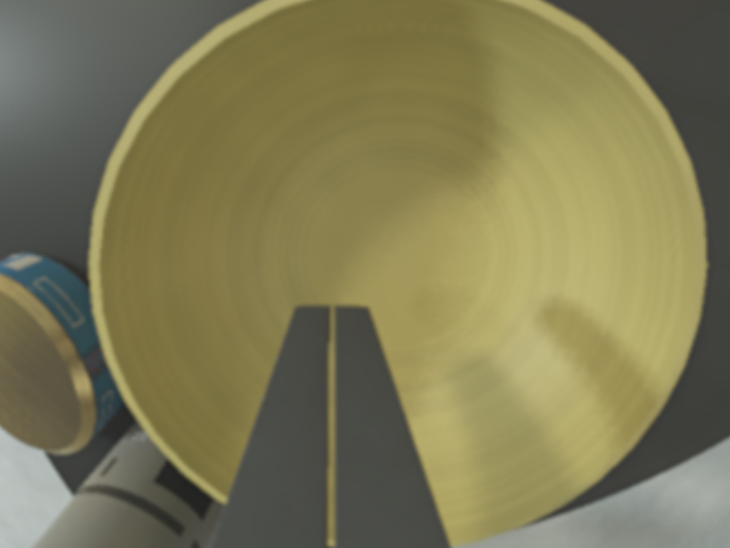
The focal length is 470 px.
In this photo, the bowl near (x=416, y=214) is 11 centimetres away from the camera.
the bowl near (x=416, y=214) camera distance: 11 centimetres
